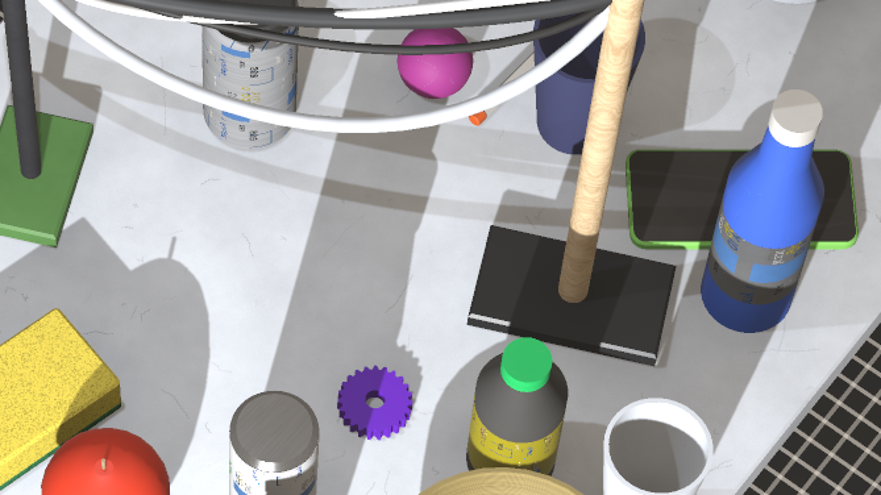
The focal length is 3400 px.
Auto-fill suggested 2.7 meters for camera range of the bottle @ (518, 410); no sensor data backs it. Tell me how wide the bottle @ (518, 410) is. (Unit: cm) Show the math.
Depth ≈ 205.6 cm
Opposite edges: (474, 400), (563, 412)
Size in the image = sqrt((563 - 474)^2 + (412 - 400)^2) = 90 px
Real size = depth * size in the image / focal length = 205.6 * 90 / 3400 = 5.4 cm
